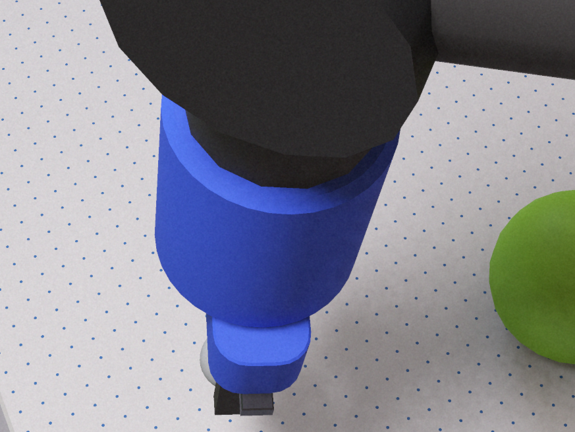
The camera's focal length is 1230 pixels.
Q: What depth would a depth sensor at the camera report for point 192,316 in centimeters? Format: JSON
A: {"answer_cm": 60.5}
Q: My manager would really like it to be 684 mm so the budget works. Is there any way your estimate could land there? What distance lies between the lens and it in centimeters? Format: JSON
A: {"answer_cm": 60.5}
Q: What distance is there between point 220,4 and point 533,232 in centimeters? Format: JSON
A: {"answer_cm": 33.9}
